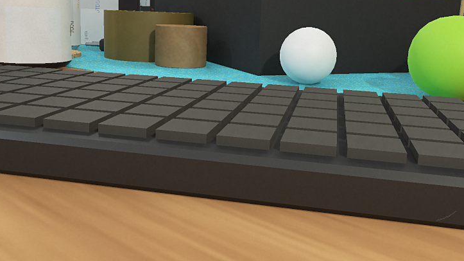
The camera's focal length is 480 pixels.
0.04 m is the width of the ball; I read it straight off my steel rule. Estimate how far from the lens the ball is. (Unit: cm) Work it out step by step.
Real size ~ 4.0 cm (from the question)
Edge pixels: (287, 75), (327, 35)
Size in pixels = sqrt((327 - 287)**2 + (75 - 35)**2) = 57 px
Depth = focal length * real size / size in pixels = 480 * 4.0 / 57 = 33.7 cm
